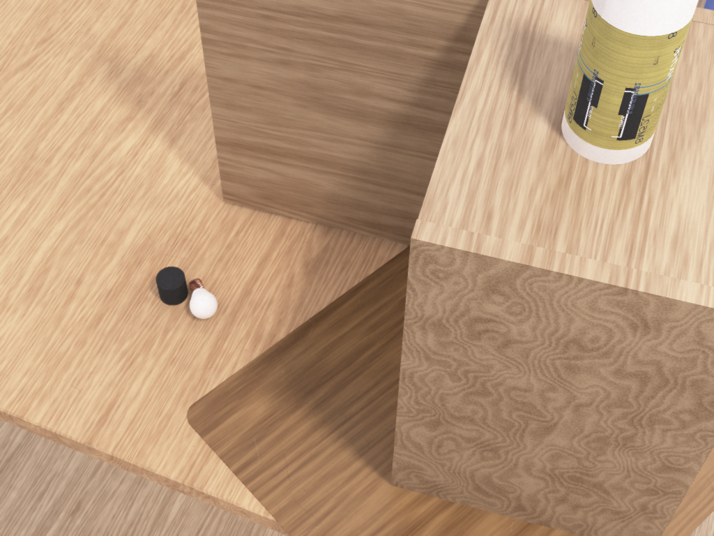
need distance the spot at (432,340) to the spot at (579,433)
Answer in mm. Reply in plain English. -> About 150 mm.
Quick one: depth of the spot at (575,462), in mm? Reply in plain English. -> Maybe 921 mm.
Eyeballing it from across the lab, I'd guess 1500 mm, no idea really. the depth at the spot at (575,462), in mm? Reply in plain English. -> The depth is 921 mm.
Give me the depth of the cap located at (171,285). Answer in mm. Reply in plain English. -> About 1154 mm.
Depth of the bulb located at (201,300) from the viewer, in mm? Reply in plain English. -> Roughly 1144 mm from the viewpoint.
